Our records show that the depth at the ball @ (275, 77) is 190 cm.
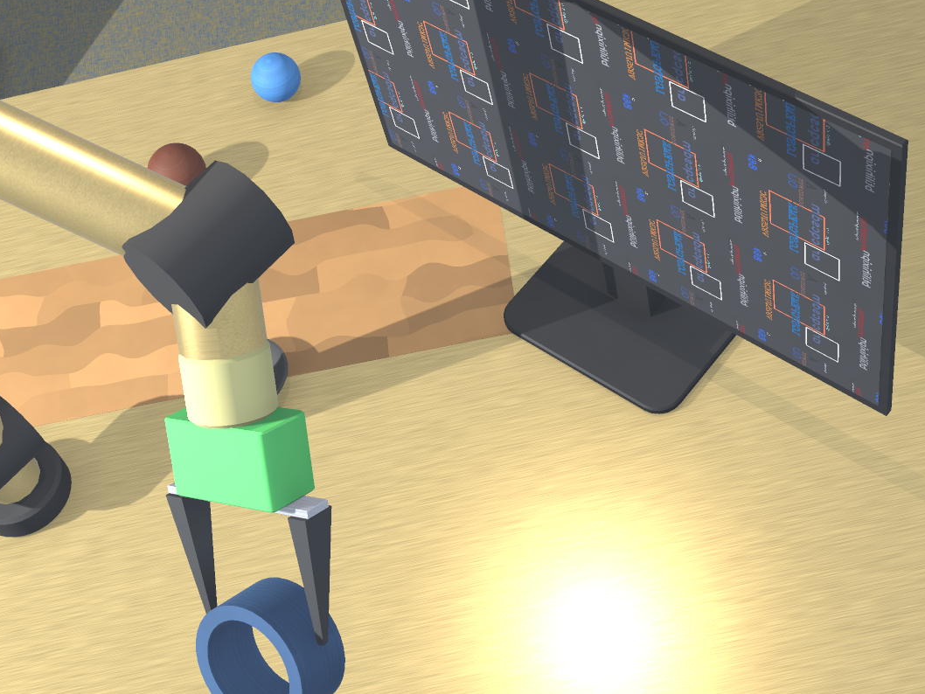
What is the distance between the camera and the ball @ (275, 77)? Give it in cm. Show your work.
Depth = 190.0 cm (from the question)
There's nothing to calculate: the depth is 190.0 cm.
